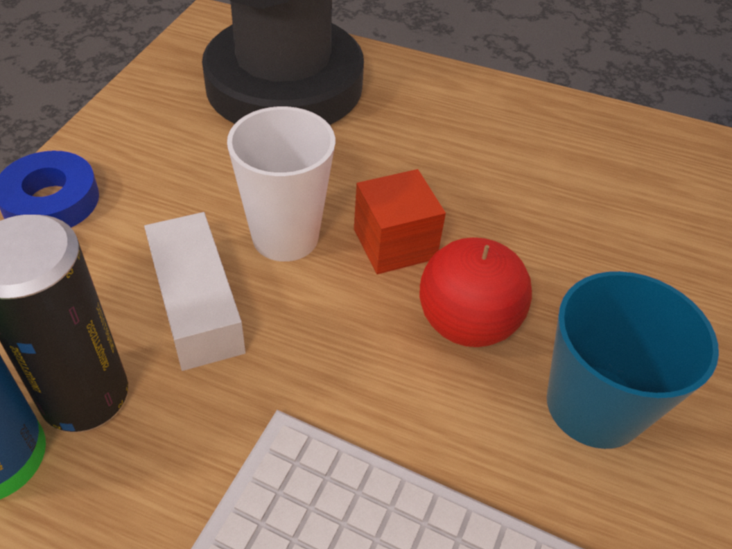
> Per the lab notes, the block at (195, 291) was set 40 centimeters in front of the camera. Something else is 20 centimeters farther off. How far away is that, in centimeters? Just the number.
60
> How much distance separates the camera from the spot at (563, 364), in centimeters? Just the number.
35.5
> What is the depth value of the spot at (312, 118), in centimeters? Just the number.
42.7
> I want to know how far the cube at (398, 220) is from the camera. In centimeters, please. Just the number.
42.9
